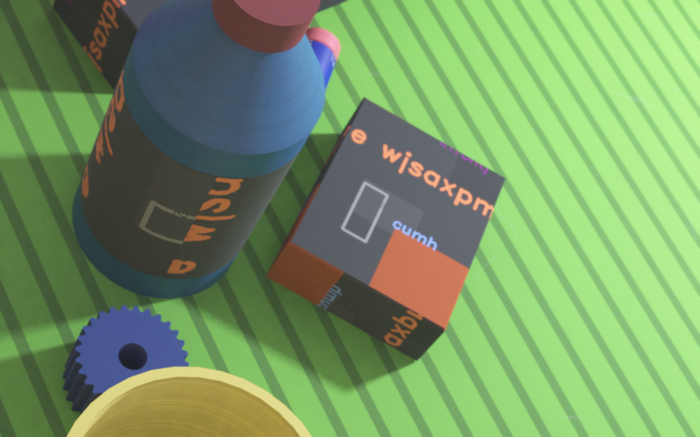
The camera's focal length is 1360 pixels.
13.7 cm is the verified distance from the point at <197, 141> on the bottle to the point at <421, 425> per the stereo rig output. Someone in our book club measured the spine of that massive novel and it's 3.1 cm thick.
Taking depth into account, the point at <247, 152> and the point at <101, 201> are 6.4 cm apart.
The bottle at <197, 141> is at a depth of 36.7 cm.
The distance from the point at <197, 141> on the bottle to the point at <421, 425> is 13.7 cm.
